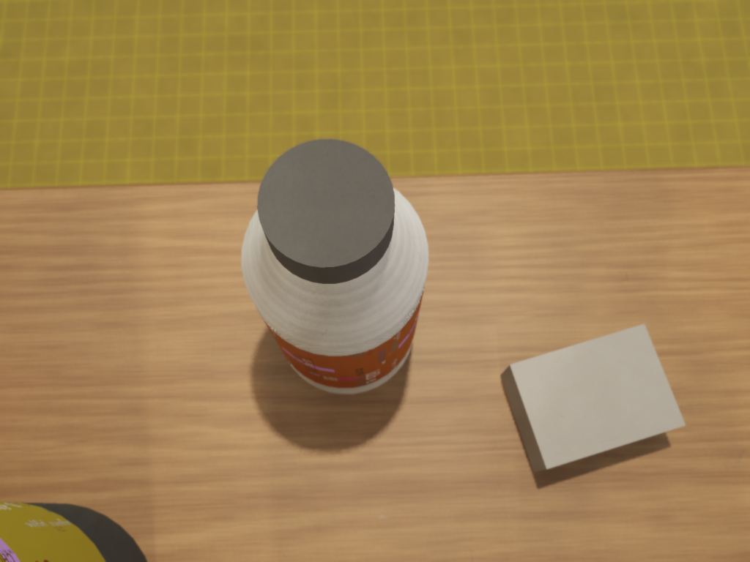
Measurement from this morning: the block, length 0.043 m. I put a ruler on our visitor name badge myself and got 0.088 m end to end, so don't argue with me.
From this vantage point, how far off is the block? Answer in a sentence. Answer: That's 0.22 m.
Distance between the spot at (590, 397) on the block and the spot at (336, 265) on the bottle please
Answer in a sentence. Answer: I get 0.109 m.
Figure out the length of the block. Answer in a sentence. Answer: I'll go with the given 0.043 m.
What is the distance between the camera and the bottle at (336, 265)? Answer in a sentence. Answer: That's 0.141 m.
